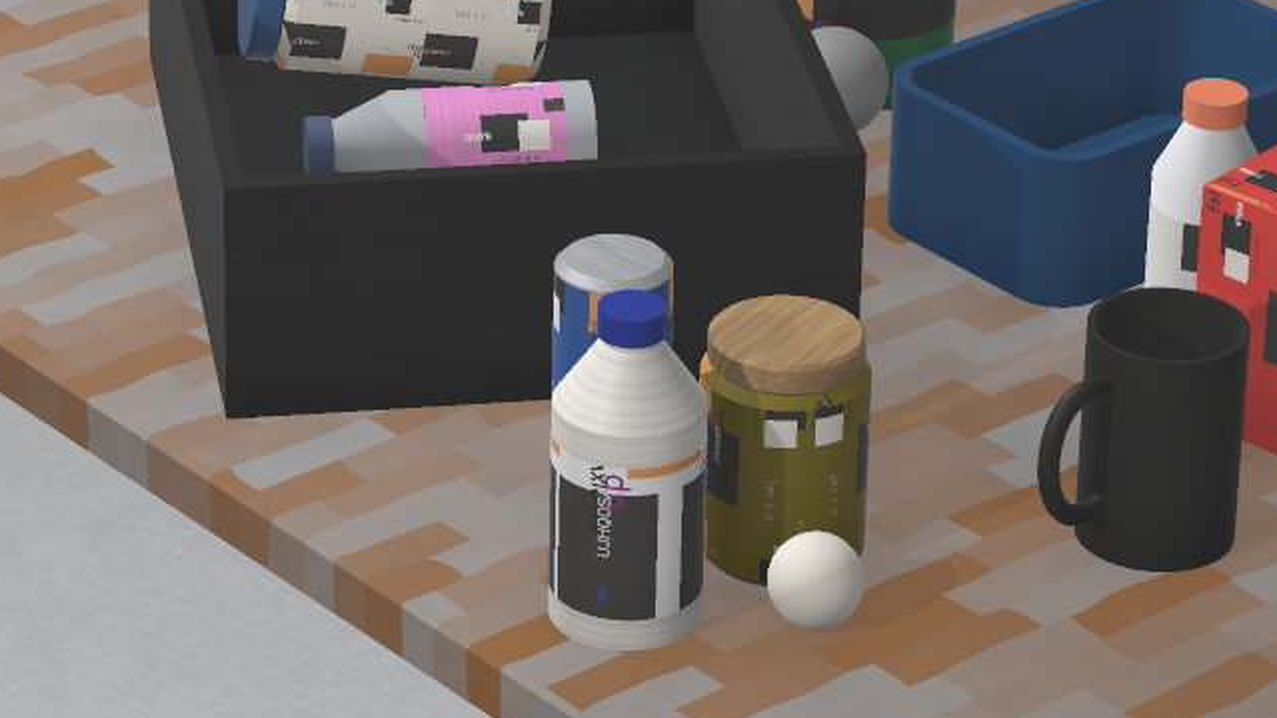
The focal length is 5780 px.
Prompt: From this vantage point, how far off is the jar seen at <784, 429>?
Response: 2.52 m

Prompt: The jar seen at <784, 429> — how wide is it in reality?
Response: 0.07 m

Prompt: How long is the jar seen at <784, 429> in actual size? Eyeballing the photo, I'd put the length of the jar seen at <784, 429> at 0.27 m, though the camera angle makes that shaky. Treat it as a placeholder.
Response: 0.11 m

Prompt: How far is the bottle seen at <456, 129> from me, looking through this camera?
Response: 2.88 m

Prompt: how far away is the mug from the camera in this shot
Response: 2.55 m

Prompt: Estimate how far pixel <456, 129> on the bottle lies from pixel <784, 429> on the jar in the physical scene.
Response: 0.4 m

